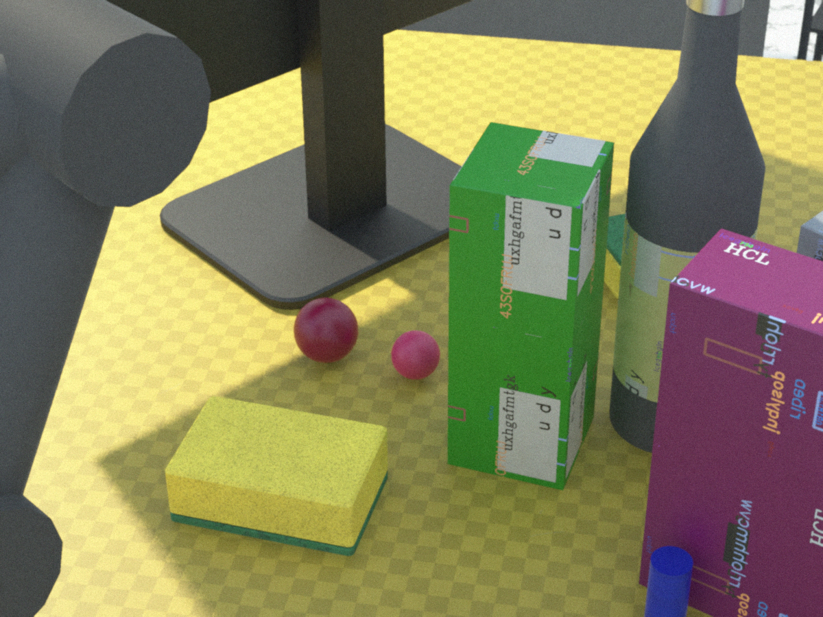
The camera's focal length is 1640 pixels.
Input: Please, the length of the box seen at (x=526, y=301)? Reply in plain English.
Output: Along its longest axis, the box seen at (x=526, y=301) measures 21.2 centimetres.
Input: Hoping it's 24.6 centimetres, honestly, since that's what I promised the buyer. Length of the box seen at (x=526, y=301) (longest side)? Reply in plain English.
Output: The longest visible dimension of the box seen at (x=526, y=301) is 21.2 centimetres.
